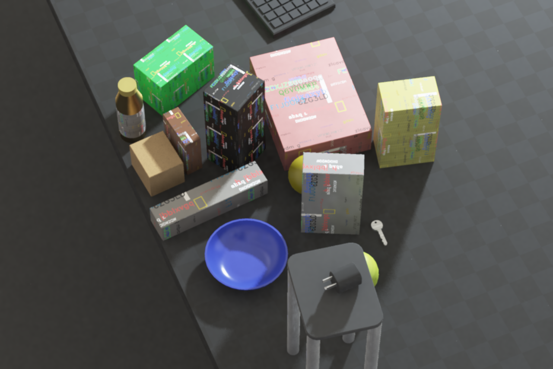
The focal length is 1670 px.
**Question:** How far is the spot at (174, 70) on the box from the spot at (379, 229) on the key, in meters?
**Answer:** about 0.43 m

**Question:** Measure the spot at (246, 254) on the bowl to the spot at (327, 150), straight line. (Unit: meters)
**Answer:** about 0.23 m

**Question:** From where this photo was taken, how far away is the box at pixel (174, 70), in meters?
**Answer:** about 2.79 m

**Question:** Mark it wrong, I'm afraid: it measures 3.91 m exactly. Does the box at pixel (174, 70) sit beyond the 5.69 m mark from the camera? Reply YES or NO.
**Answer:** NO

